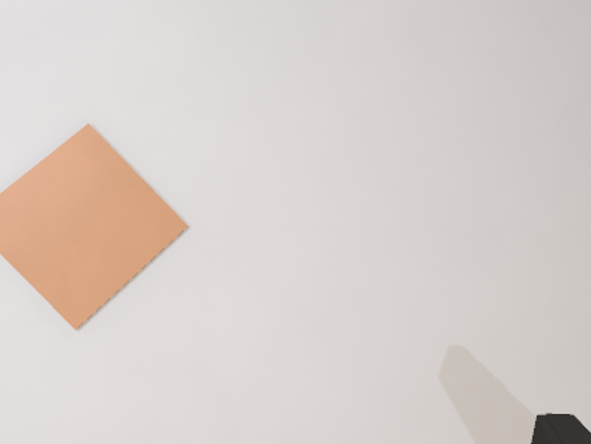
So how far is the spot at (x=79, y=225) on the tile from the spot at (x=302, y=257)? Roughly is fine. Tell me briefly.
The distance is about 0.12 metres.
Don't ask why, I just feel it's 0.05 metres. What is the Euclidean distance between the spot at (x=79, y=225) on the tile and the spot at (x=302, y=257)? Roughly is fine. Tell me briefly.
My estimate is 0.12 metres.
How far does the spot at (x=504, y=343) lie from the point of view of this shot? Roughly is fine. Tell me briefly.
Around 0.34 metres.
